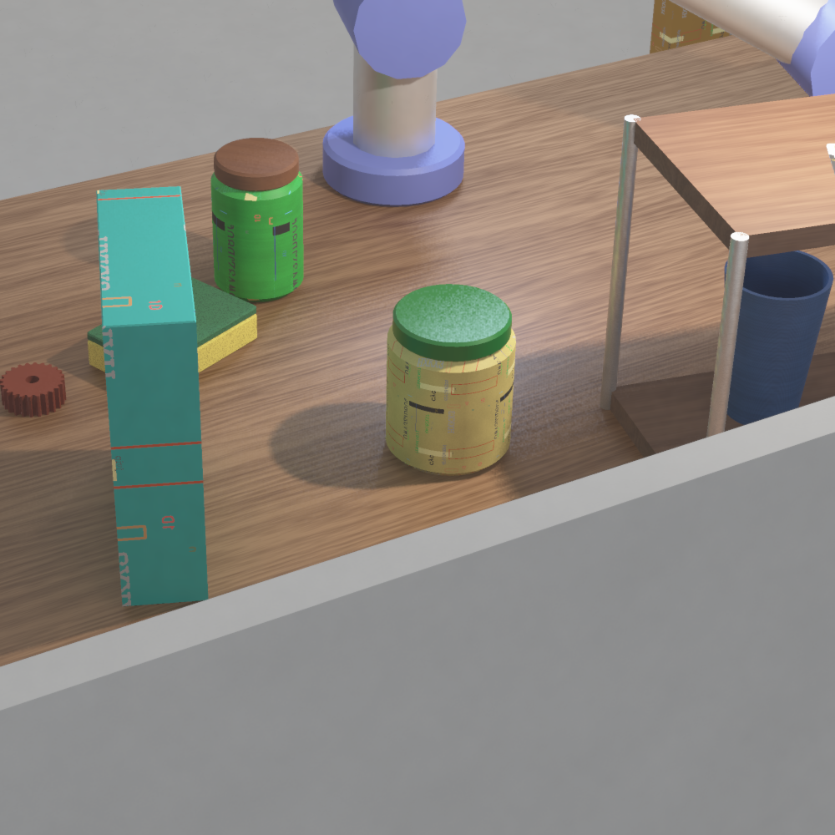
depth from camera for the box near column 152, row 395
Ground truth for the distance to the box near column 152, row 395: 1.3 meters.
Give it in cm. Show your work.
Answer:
Distance = 130.0 cm (your figure)
There's nothing to calculate: the depth is 130.0 cm.
